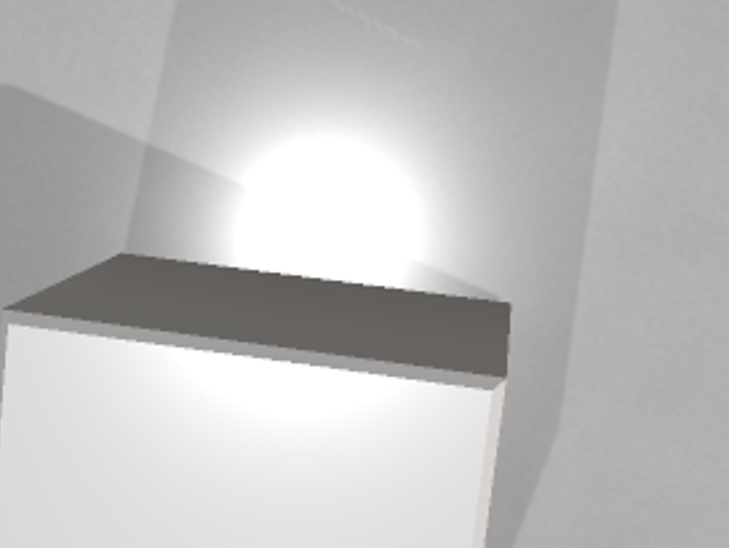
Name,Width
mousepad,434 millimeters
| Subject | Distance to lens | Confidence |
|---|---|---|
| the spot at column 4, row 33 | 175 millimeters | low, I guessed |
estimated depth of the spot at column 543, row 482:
204 millimeters.
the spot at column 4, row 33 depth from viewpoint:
203 millimeters.
